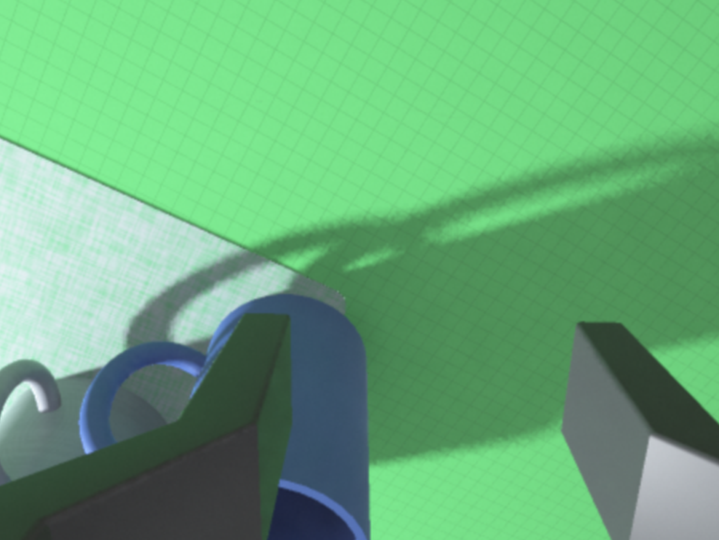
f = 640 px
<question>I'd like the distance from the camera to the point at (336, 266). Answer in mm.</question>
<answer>297 millimetres.</answer>
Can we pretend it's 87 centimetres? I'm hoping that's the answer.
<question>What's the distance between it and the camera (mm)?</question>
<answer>297 millimetres.</answer>
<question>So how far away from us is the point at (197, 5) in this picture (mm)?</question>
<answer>246 millimetres.</answer>
